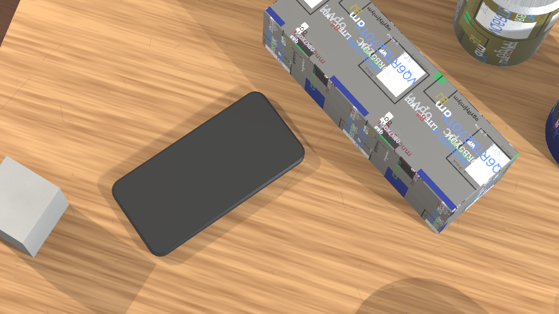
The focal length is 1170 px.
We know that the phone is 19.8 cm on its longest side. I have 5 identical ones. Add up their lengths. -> 99 cm
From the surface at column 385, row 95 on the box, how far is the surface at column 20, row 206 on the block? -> 38.8 cm
